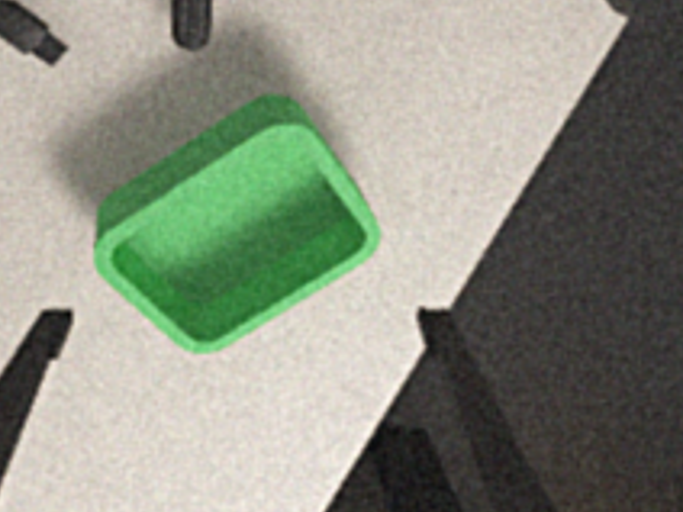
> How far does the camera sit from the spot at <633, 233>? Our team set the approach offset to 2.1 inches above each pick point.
60 inches
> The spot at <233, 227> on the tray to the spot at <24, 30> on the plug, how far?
5.9 inches
